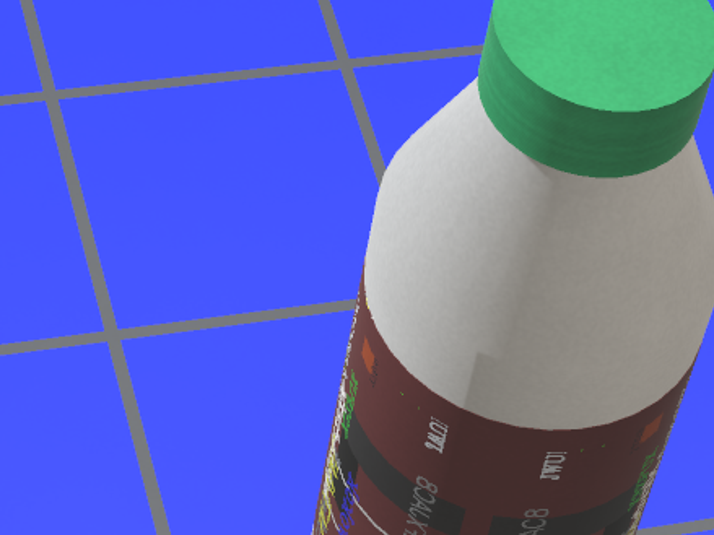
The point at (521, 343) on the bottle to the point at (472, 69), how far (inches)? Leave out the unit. 6.8
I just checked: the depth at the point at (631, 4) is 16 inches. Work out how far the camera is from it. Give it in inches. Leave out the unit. 16
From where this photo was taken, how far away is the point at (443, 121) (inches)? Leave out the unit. 16.8
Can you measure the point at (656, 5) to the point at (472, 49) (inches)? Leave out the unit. 7.3
